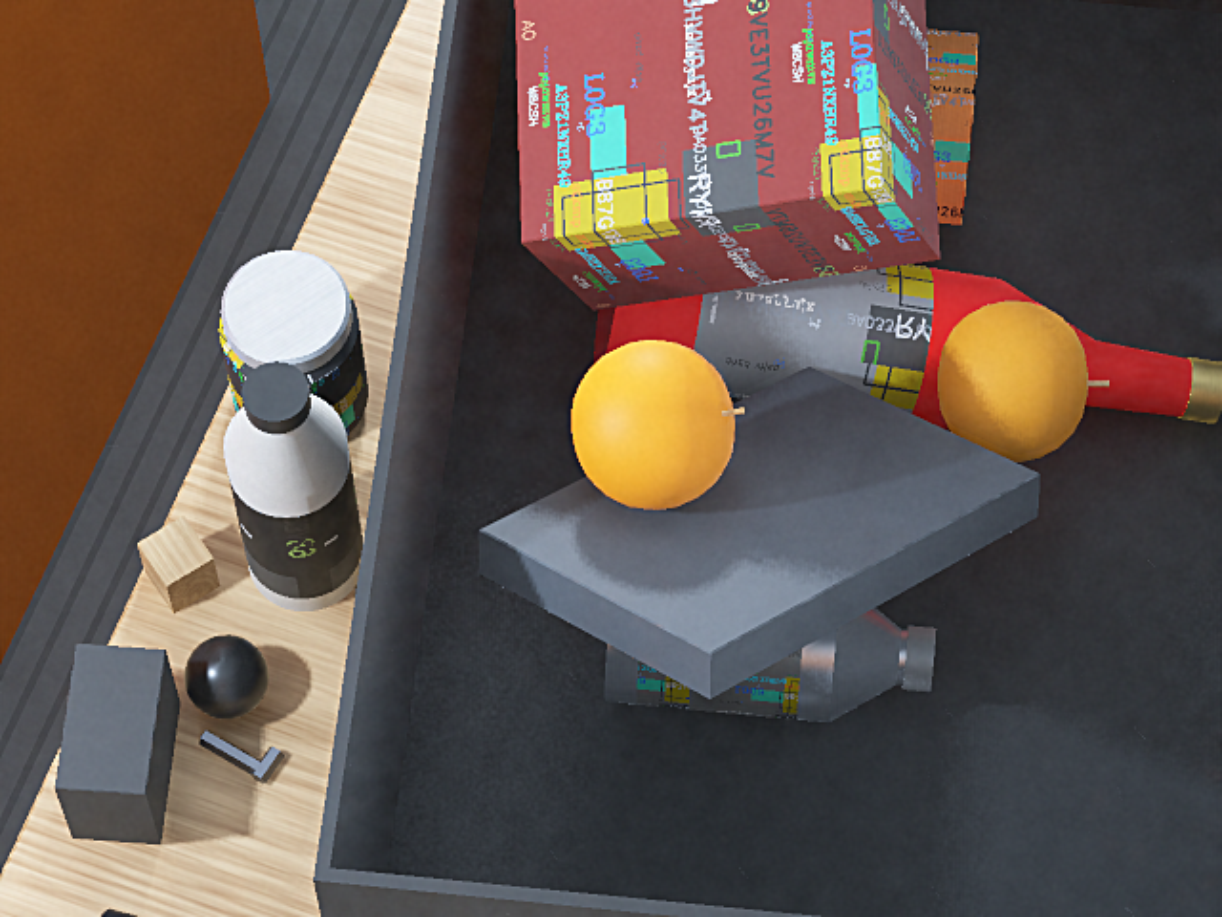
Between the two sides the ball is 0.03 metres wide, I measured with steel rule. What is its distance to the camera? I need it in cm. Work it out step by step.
Physical size ≈ 3.0 cm (your figure)
Edge pixels: (184, 676), (268, 676)
Size in pixels = 268 - 184 = 84 px
Focal length ≈ 4180 px
Distance from the camera = focal length * physical size / size in pixels = 4180 * 3.0 / 84 = 149.3 cm
